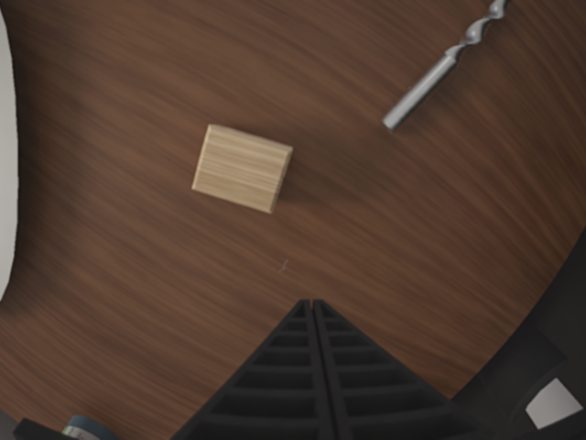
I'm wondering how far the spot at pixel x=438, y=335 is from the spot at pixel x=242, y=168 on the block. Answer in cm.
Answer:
Just about 15.1 cm.
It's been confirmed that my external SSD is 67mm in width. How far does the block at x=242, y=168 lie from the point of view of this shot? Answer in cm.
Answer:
I'd estimate 12 cm.
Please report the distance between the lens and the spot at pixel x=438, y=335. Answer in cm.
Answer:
Around 17 cm.
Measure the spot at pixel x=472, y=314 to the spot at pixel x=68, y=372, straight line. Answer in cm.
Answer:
roughly 29.3 cm
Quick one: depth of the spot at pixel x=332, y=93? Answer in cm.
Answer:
Maybe 13.3 cm.
